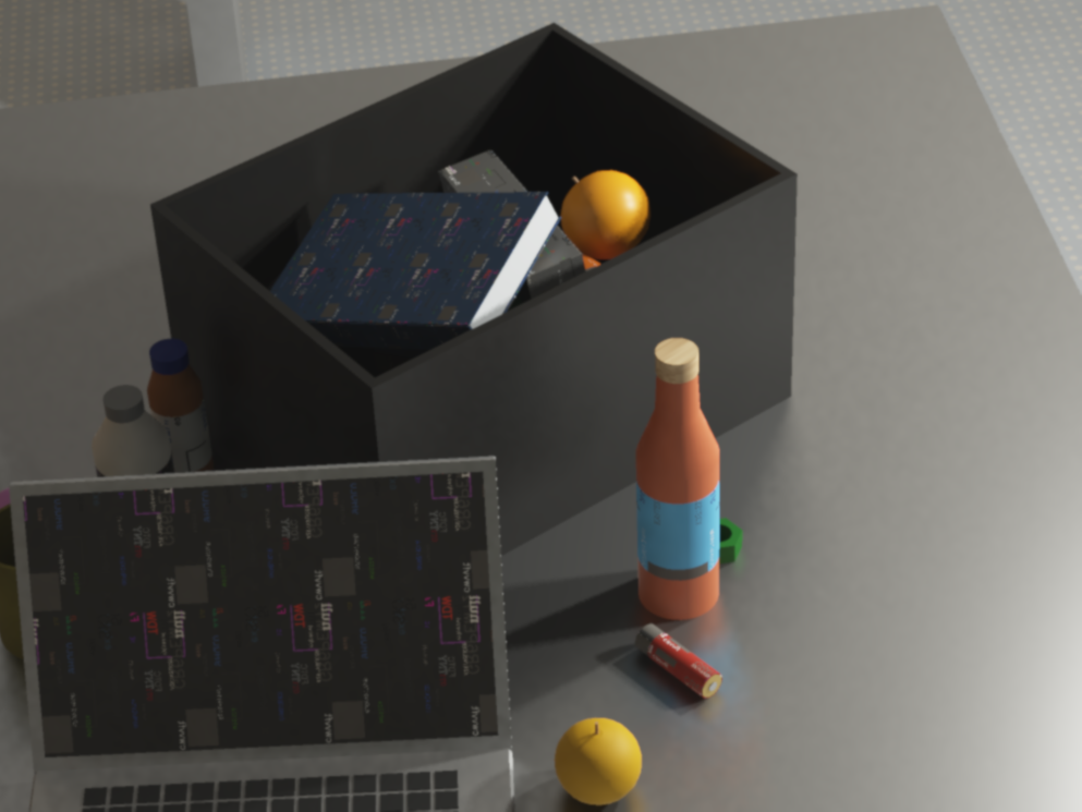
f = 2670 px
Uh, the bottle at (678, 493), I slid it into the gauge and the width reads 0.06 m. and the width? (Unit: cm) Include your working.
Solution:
Physical span = 6.0 cm, as given
So the width is 6.0 cm.
